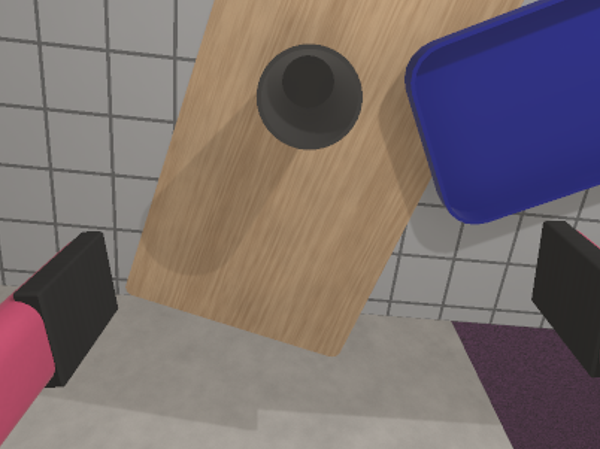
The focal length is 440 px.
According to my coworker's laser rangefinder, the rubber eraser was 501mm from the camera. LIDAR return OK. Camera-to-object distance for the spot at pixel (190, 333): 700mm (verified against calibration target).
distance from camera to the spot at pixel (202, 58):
288mm
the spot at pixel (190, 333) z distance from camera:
700mm
